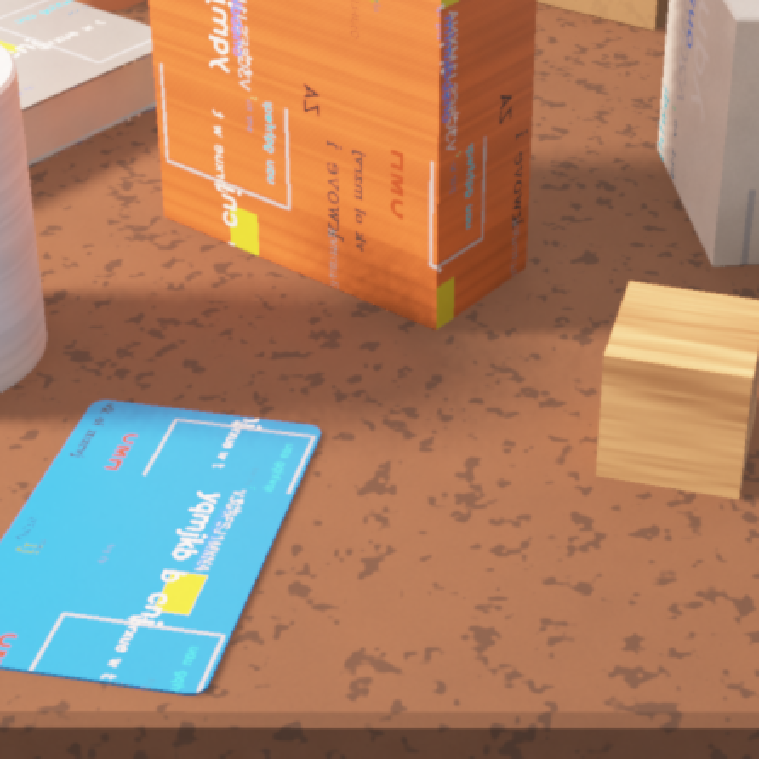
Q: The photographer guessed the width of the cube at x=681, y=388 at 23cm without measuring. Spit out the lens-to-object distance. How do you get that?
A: Physical span ≈ 3.3 cm
Endpoints: (603, 378), (756, 400)
Span in the image = √((756 - 603)² + (400 - 378)²) = 155 px
Focal length ≈ 1760 px
Distance = focal length · physical span / span in the image = 1760 · 3.3 / 155 = 37.5 cm
